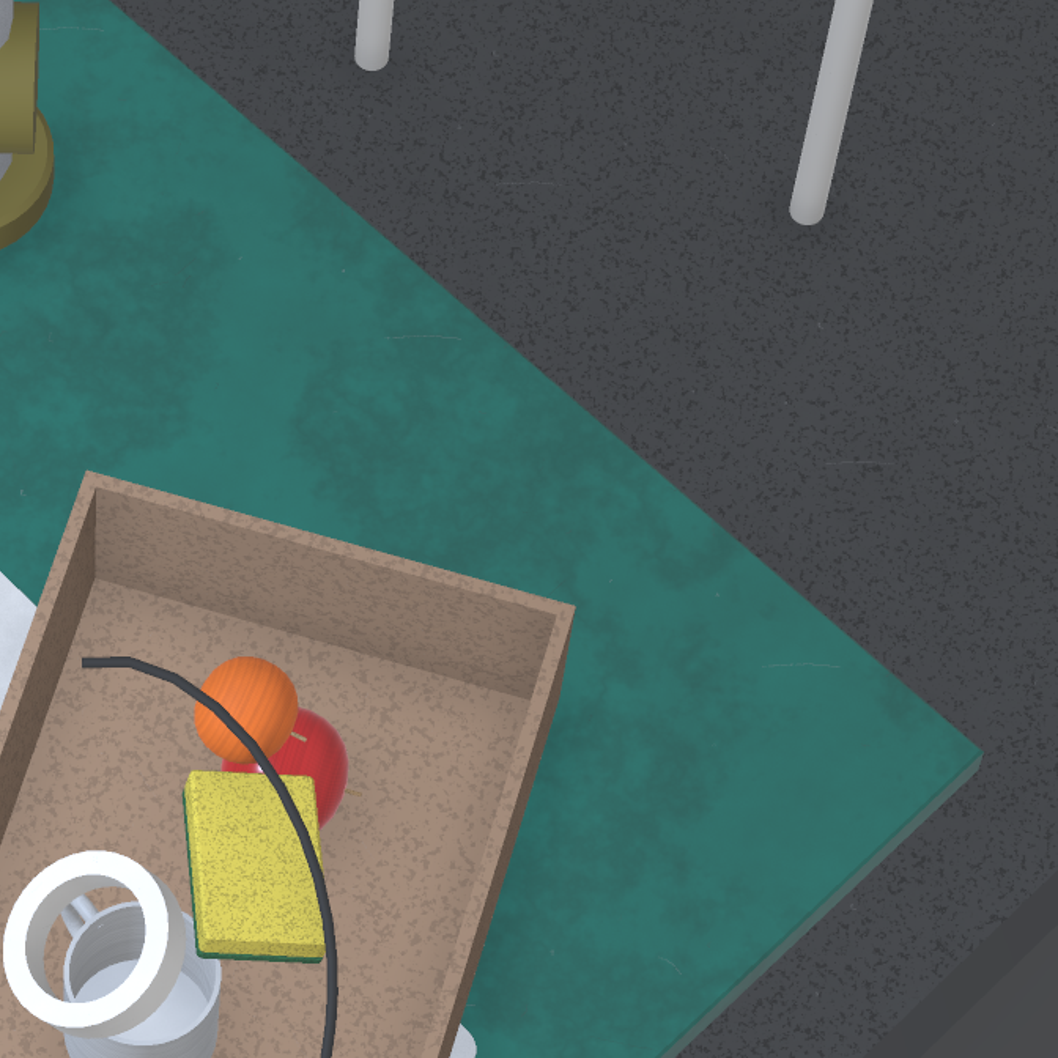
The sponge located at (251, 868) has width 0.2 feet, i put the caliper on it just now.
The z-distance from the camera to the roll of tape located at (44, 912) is 9.2 feet.
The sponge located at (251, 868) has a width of 0.2 feet.
